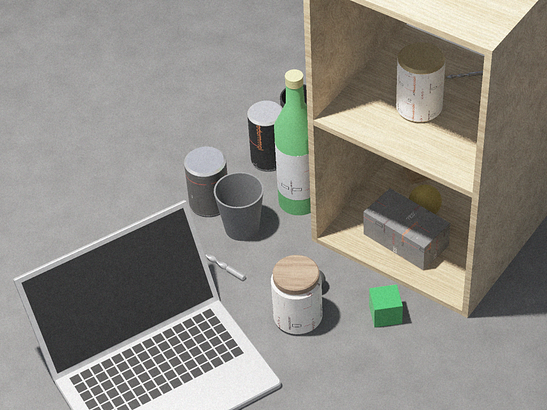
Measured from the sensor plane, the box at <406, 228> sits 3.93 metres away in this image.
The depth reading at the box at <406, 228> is 3.93 metres.
